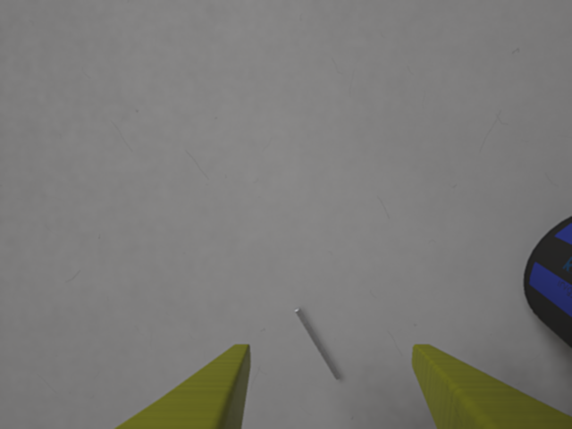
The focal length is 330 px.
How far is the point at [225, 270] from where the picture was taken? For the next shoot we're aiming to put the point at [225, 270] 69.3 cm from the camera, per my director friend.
The camera is separated from the point at [225, 270] by 17.5 cm.

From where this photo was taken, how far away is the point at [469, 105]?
Seen from the camera, the point at [469, 105] lies at a depth of 14.3 cm.

